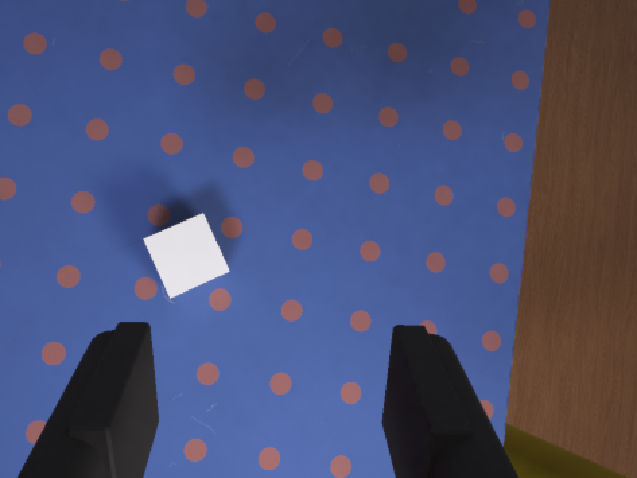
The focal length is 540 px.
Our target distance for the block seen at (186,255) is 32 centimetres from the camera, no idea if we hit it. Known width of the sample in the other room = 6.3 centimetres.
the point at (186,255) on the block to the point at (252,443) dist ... 9.9 centimetres.
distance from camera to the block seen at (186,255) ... 23.2 centimetres.
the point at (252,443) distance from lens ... 26 centimetres.
